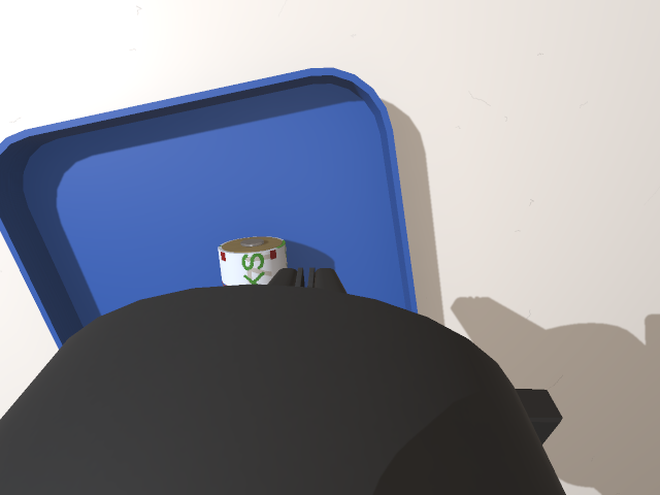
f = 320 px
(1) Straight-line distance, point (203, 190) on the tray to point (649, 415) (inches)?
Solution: 12.8
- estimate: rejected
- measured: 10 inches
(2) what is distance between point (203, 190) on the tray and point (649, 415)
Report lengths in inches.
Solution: 10
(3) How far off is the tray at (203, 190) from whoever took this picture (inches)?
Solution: 5.2
